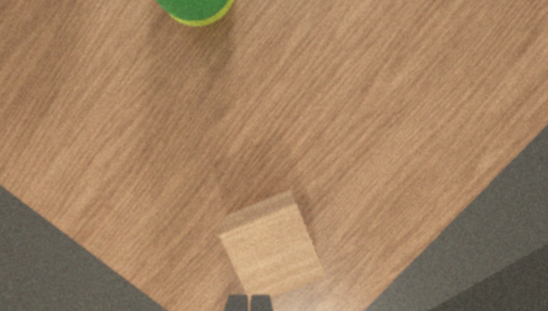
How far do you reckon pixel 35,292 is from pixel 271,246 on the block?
0.19 m.
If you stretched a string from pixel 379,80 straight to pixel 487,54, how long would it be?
0.069 m.
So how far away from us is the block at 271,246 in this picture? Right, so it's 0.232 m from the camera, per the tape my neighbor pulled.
0.232 m.
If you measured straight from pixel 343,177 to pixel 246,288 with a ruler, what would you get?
0.094 m.
